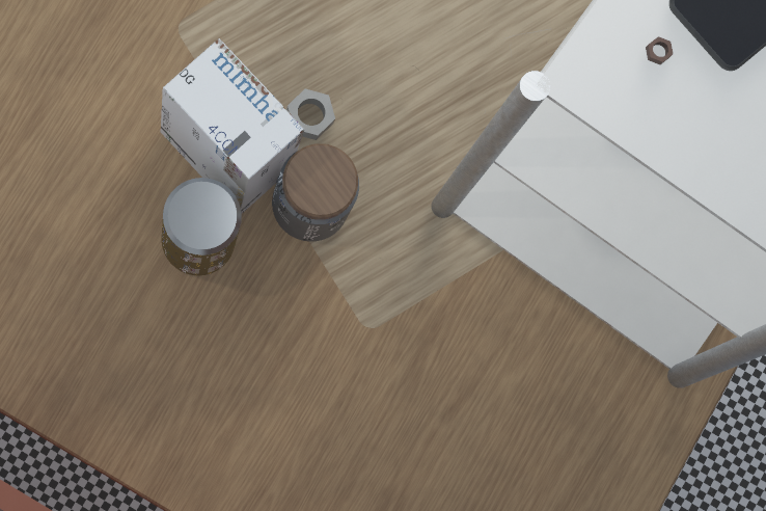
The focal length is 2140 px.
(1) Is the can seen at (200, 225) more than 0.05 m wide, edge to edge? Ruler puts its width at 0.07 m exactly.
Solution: Yes.
